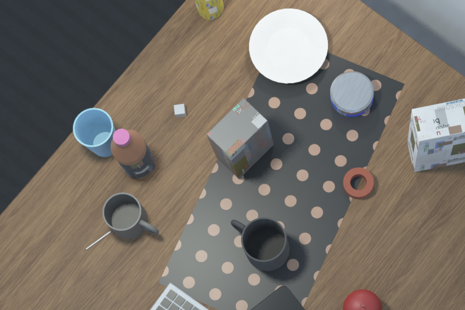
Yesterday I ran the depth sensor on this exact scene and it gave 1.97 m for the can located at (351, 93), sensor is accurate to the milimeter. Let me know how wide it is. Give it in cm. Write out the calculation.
Distance ≈ 197.0 cm (your figure)
Edge pixels: (330, 93), (373, 93)
Size in the image = 373 - 330 = 43 px
Focal length ≈ 1210 px
Real size = distance · size in the image / focal length = 197.0 · 43 / 1210 = 7.0 cm
